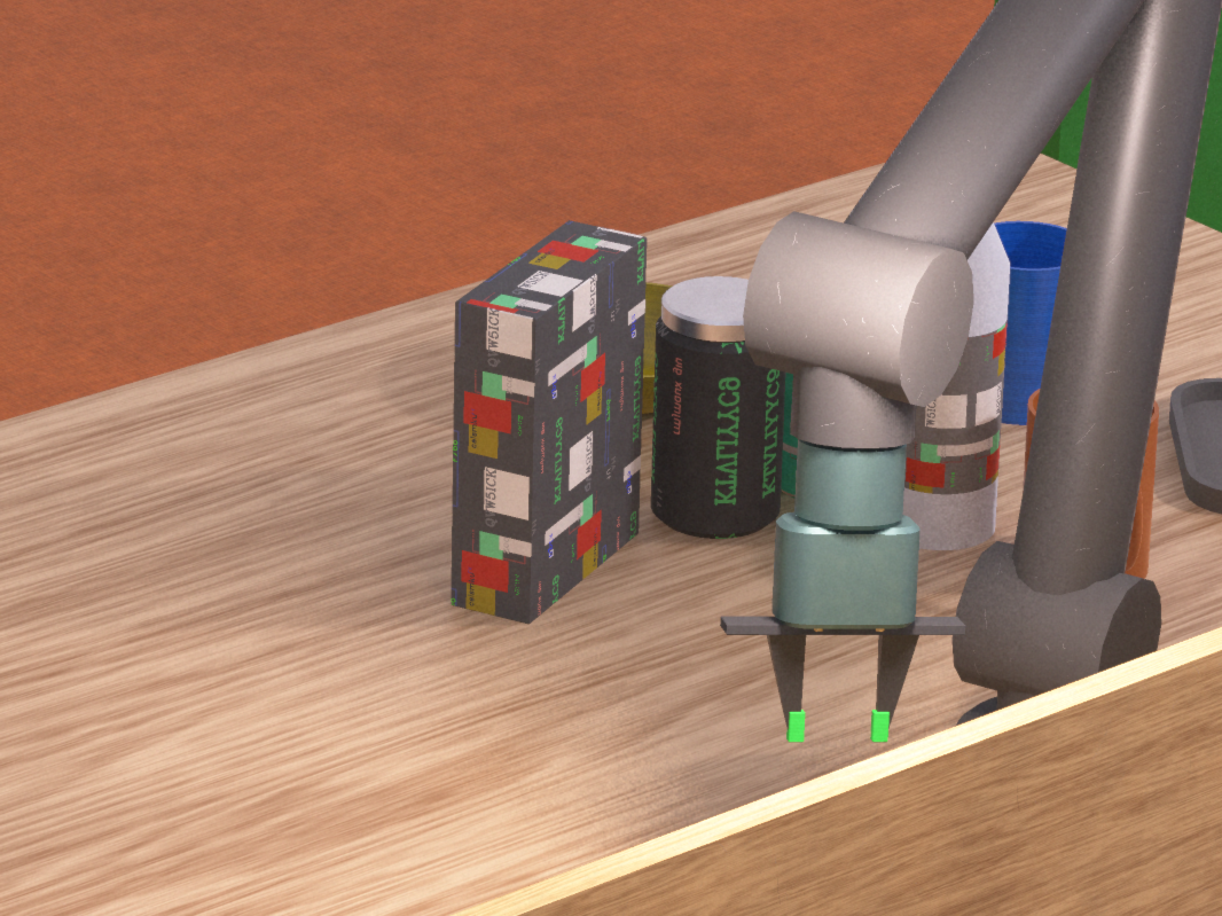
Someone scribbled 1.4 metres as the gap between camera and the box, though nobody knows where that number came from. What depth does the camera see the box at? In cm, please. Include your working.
Physical size ≈ 24.0 cm
Opposite edges: (541, 614), (552, 233)
Size in pixels = √((552 − 541)² + (614 − 233)²) = 381 px
Focal length ≈ 5870 px
Depth = focal length × physical size / size in pixels = 5870 × 24.0 / 381 = 369.8 cm
